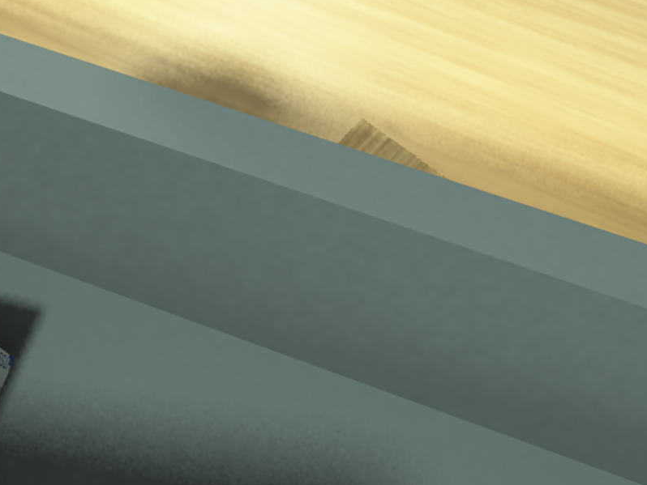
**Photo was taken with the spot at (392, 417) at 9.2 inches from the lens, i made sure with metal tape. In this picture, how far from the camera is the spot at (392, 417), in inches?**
The answer is 9.2 inches.

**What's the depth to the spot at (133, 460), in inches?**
That's 9 inches.

